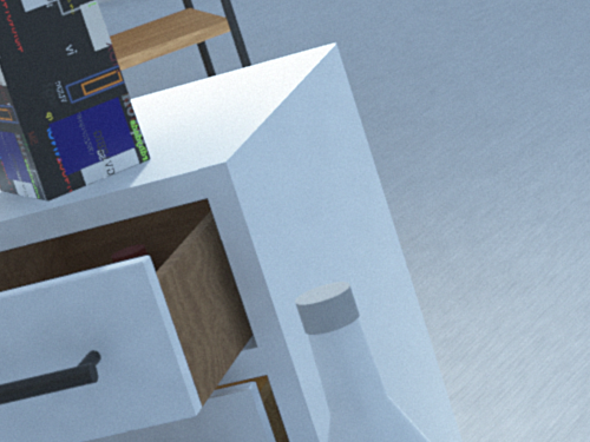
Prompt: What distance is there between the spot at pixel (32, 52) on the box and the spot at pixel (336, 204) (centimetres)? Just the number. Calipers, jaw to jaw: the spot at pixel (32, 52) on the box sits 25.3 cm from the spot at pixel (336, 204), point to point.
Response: 25.3

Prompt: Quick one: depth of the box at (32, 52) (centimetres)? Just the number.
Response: 129.5

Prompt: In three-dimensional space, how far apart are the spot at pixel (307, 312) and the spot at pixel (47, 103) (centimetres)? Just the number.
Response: 26.8

